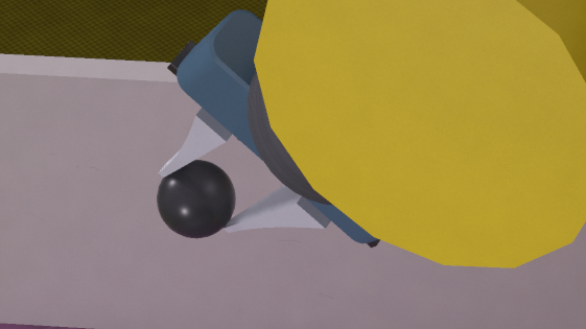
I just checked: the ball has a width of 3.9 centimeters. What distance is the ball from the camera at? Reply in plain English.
The z-distance from the camera to the ball is 59.7 centimeters.
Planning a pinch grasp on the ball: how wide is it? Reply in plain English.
The width across the ball works out to 3.9 centimeters.
